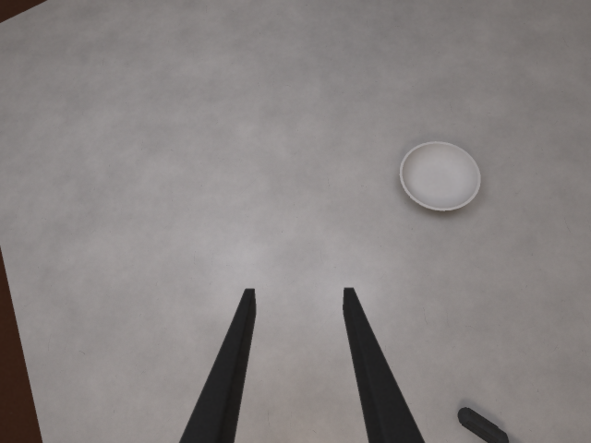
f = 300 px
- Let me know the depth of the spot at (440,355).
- 312 millimeters
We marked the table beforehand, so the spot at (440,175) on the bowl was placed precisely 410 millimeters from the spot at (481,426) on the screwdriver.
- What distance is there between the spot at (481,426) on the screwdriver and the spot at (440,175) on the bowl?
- 410 millimeters
